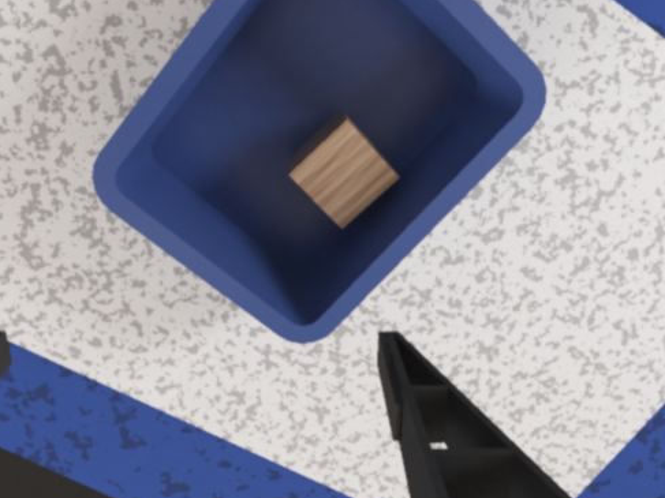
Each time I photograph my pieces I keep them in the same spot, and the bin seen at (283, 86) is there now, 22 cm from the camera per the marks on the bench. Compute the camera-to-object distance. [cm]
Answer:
That's given as 22 centimetres.
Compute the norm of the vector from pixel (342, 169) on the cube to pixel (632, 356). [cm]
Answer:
Straight line: 17.1 centimetres.
